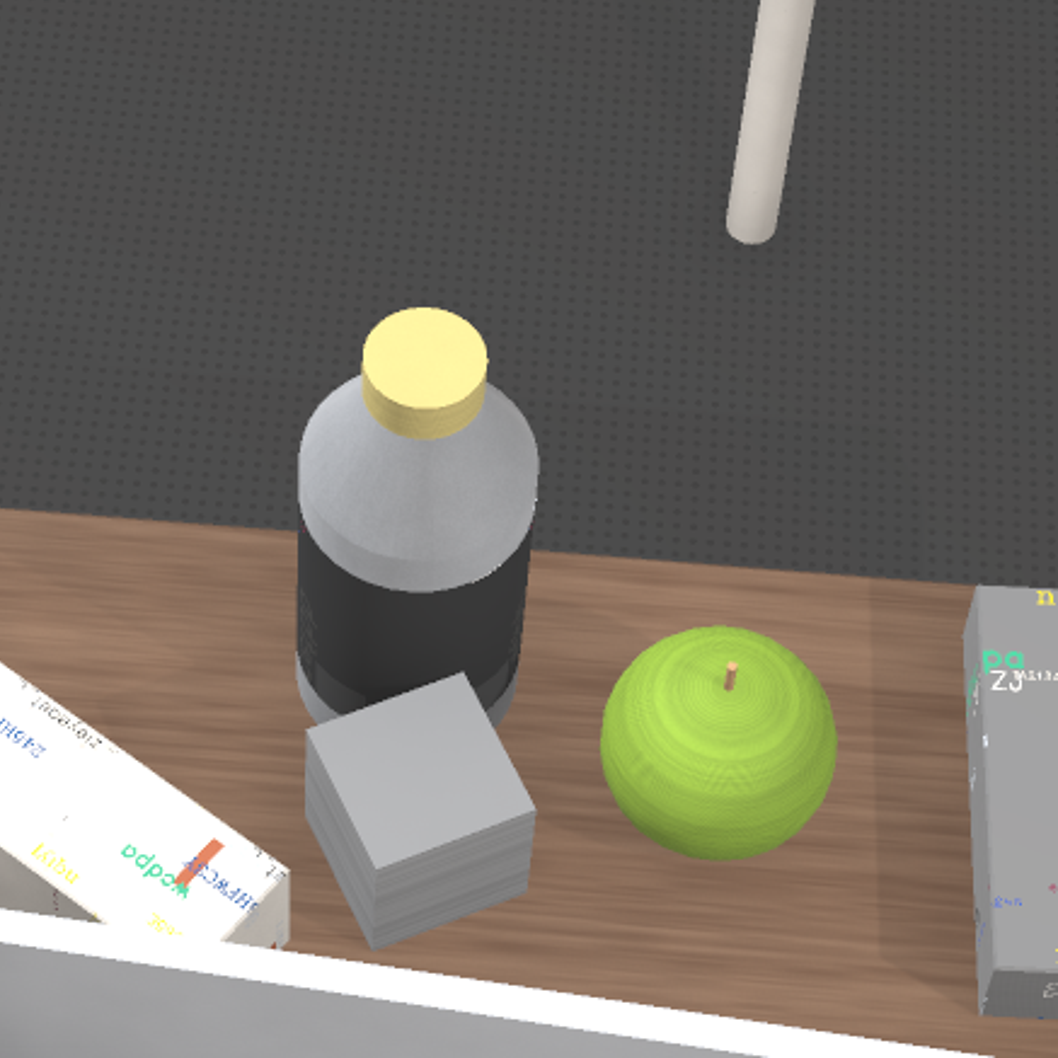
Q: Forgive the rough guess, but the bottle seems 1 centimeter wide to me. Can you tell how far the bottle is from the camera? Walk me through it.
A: Physical size ≈ 5.8 cm
Endpoints: (298, 513), (532, 519)
Size in the image = √((532 − 298)² + (519 − 513)²) = 234 px
Focal length ≈ 4040 px
Distance from the camera = focal length × physical size ÷ size in the image = 4040 × 5.8 ÷ 234 = 100.1 cm
